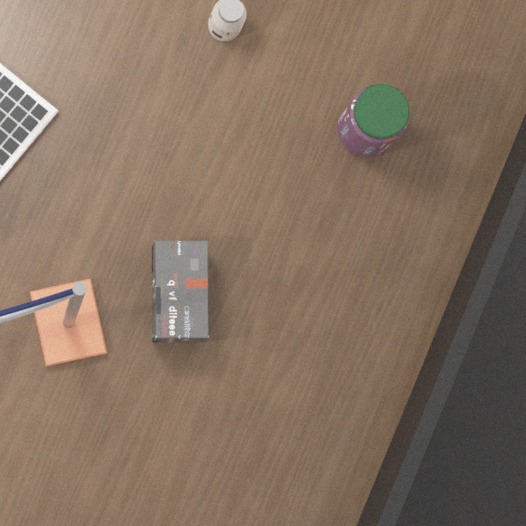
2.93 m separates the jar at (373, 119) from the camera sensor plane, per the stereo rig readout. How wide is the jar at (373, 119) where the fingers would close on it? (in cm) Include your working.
Distance from the camera ~ 293.0 cm (given)
Opposite edges: (353, 99), (394, 141)
Size in pixels = sqrt((394 - 353)**2 + (141 - 99)**2) = 59 px
Focal length ~ 2380 px
True size = distance from the camera * size in pixels / focal length = 293.0 * 59 / 2380 = 7.3 cm
